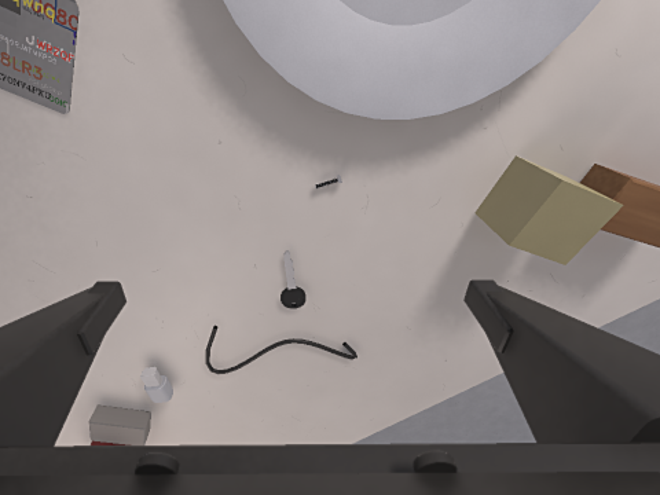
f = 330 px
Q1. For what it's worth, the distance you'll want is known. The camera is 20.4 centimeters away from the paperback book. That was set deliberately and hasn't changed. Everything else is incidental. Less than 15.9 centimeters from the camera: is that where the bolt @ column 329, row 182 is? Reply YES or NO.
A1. NO

